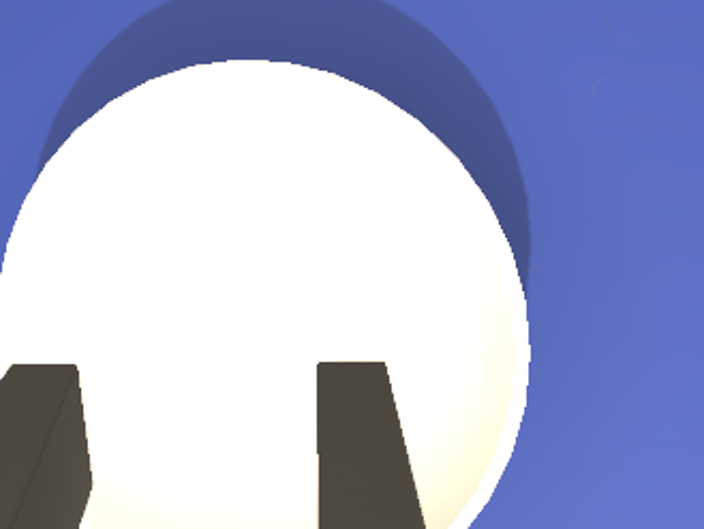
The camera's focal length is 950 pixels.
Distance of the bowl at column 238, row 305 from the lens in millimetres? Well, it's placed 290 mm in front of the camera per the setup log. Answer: 290 mm
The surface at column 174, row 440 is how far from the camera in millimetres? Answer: 295 mm
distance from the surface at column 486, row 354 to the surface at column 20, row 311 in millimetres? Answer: 135 mm
